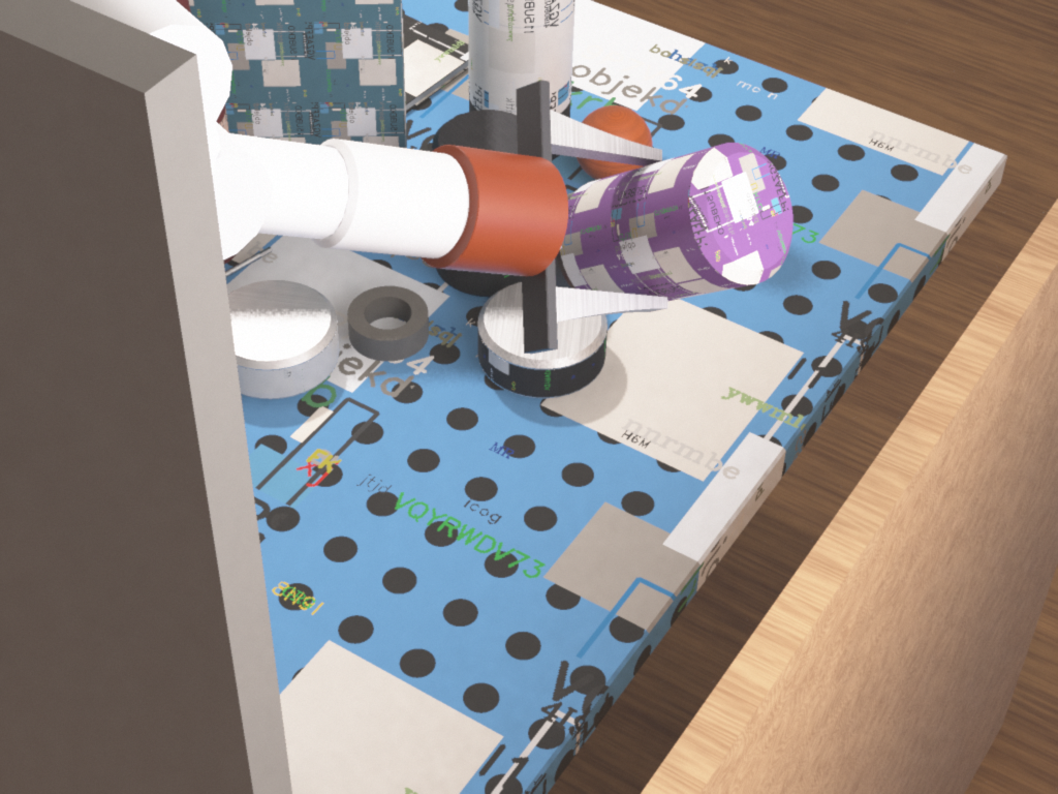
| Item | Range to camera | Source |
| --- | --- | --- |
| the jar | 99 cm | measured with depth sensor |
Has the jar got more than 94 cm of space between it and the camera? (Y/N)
Y.

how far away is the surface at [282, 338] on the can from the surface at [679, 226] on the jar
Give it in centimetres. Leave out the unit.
42.8

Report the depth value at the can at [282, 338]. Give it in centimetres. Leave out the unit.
133

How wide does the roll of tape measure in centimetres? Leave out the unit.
5.8

